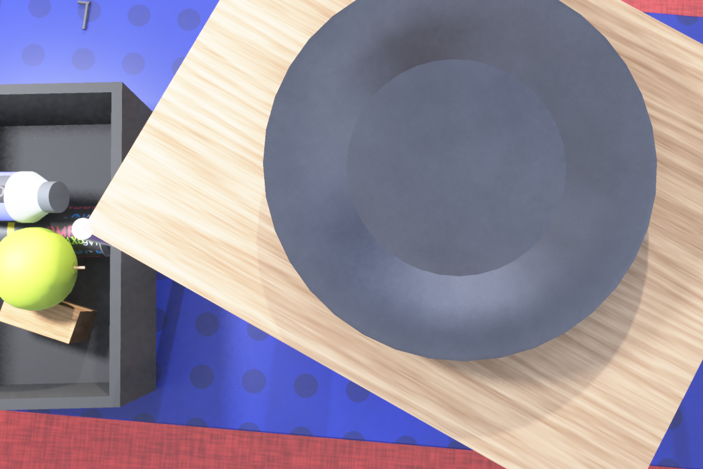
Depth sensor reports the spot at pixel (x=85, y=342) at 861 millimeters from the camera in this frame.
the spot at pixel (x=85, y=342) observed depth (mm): 861
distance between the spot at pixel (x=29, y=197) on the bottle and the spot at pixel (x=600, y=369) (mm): 599
